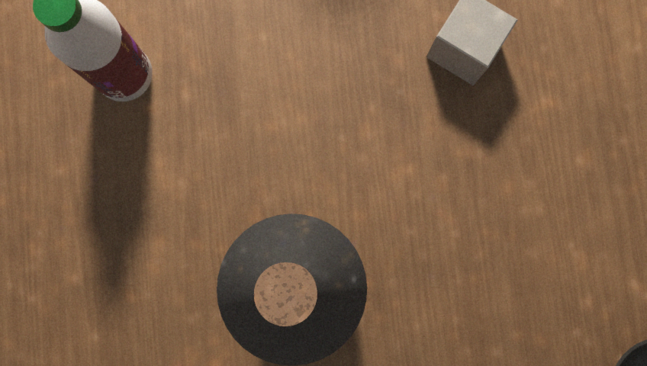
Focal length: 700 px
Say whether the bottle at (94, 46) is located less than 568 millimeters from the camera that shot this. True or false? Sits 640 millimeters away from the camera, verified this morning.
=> false
